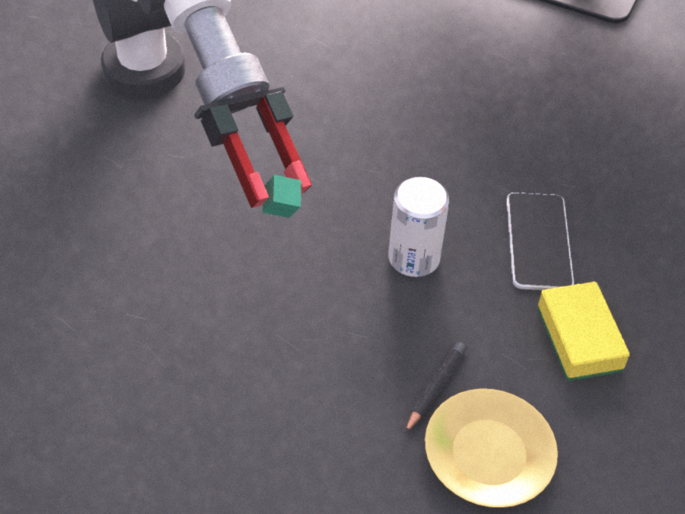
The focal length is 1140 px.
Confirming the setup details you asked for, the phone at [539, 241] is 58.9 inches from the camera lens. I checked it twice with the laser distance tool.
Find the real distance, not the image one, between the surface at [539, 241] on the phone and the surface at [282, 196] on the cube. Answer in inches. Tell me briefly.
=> Straight line: 17.3 inches.
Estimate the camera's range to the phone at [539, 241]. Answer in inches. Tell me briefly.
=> The camera is 58.9 inches from the phone at [539, 241].
